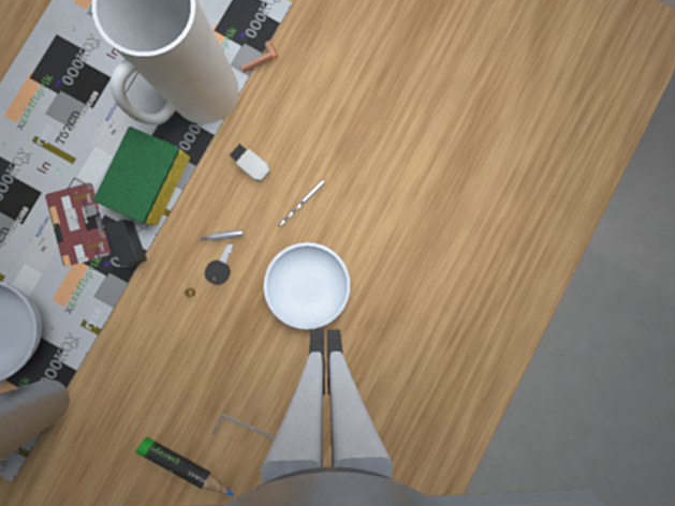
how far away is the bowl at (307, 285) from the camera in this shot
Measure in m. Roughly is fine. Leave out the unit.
0.33
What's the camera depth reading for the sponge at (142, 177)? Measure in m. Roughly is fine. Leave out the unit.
0.3
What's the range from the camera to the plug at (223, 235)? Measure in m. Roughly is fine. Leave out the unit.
0.32
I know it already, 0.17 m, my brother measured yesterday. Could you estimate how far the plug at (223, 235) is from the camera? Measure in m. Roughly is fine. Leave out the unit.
0.17
